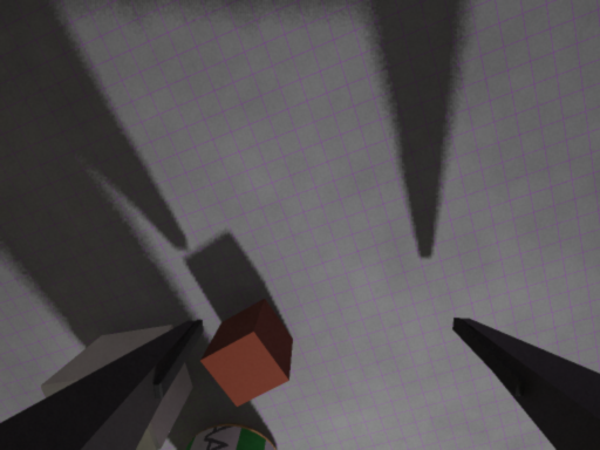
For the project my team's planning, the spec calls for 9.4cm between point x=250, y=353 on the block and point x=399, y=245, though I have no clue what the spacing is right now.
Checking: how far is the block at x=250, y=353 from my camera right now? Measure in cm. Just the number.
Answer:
10.1
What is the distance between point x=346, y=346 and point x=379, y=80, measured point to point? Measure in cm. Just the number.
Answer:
12
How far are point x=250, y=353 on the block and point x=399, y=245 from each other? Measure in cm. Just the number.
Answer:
7.7
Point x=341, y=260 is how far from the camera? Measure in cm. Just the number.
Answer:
11.9
